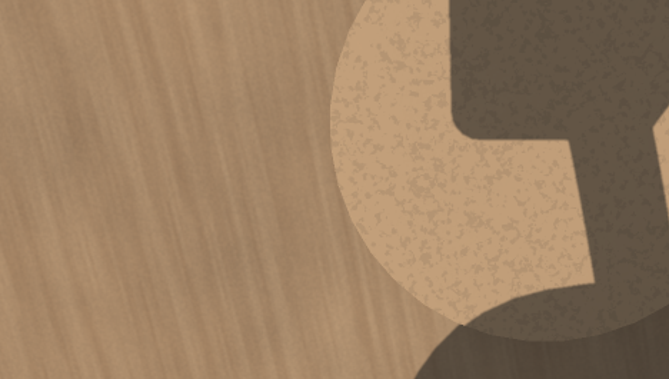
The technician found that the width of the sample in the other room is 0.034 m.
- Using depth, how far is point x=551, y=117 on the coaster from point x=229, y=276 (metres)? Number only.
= 0.074
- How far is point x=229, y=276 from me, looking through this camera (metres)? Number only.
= 0.176
